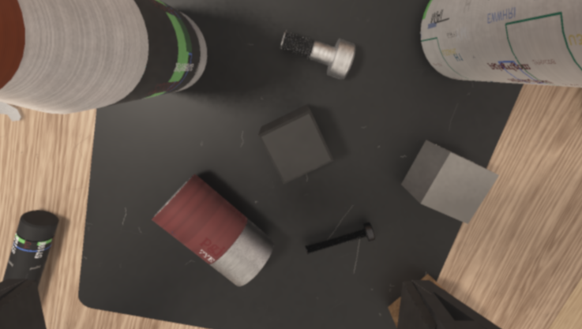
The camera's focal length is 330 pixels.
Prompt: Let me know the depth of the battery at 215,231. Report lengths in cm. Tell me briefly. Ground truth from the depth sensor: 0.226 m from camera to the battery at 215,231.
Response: From what you told me, 22.6 cm.

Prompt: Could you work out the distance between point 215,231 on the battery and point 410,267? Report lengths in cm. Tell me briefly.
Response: Straight line: 17 cm.

